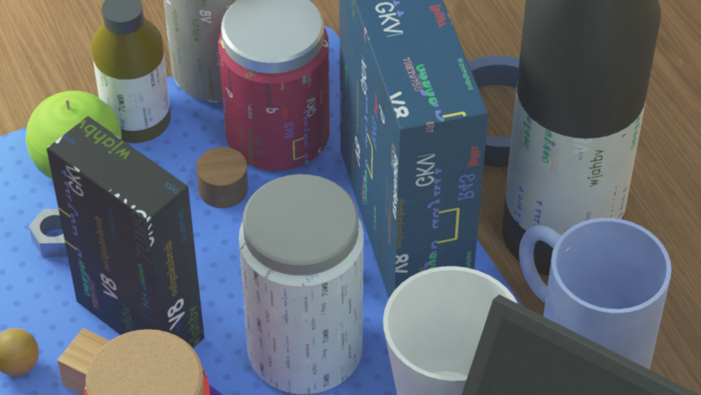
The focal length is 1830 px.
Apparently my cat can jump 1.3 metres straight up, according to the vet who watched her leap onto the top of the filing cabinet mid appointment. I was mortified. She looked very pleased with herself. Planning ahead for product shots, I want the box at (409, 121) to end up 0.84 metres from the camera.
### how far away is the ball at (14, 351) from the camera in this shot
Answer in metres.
1.261 metres.

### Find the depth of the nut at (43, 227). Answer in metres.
1.358 metres.

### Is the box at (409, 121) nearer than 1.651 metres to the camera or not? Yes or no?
Yes.

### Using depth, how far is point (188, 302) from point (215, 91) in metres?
0.233 metres.

